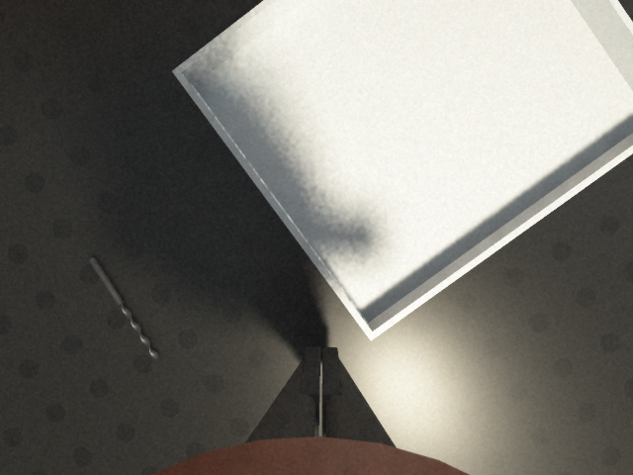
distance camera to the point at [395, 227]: 13.9 centimeters
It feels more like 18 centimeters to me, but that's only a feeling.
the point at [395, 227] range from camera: 13.9 centimeters
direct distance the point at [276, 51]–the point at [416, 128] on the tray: 7.2 centimeters
